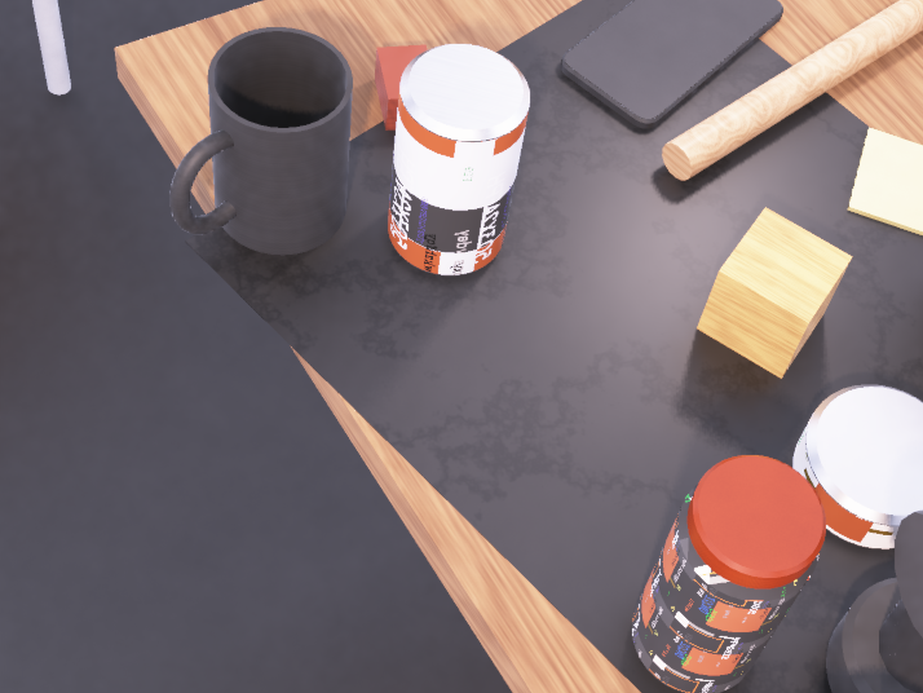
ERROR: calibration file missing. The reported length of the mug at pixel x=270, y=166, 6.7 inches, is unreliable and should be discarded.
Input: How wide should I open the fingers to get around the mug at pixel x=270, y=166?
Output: 2.9 inches.
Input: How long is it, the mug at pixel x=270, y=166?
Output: 4.8 inches.
